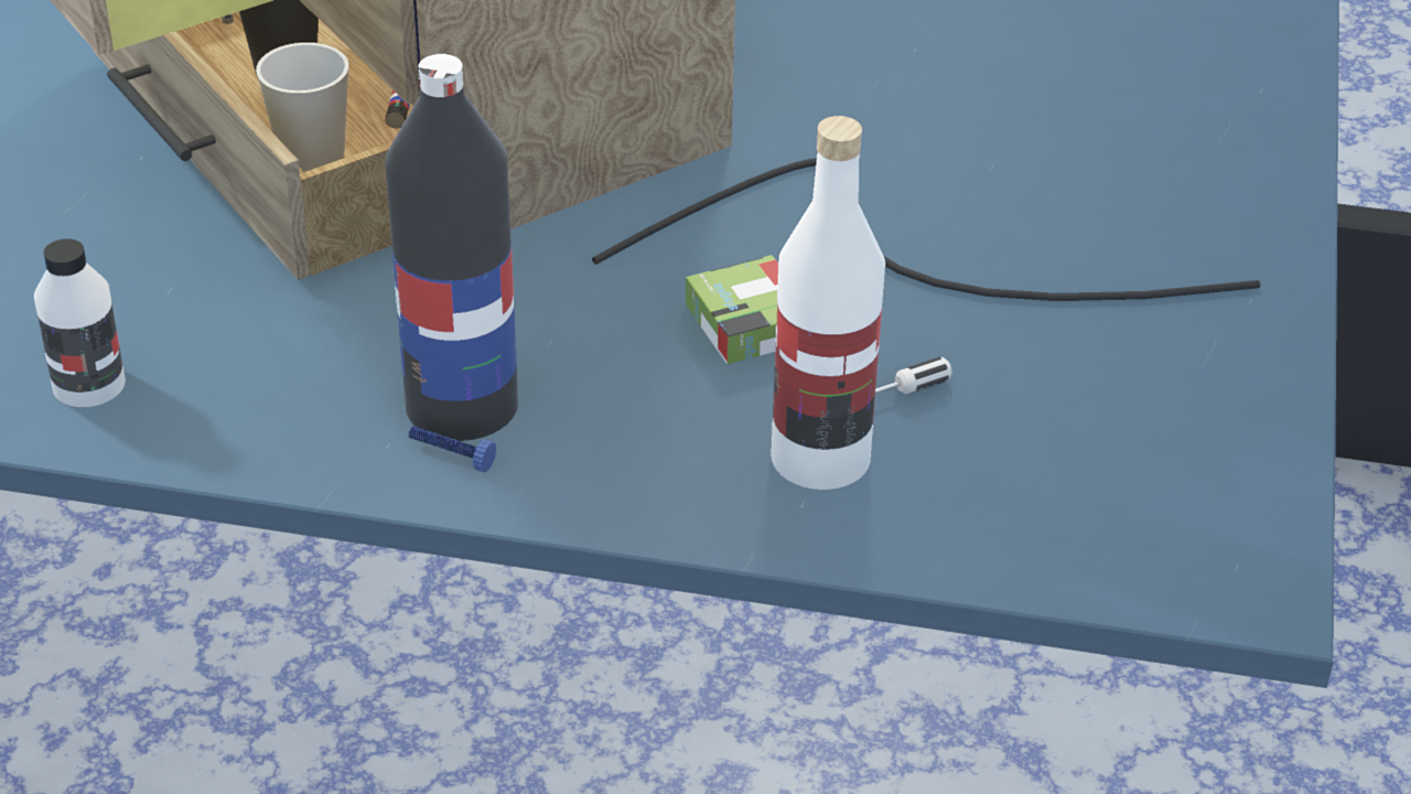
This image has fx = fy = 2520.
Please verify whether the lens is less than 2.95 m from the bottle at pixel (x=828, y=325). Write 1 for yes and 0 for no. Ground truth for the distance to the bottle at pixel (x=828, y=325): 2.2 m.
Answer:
1.
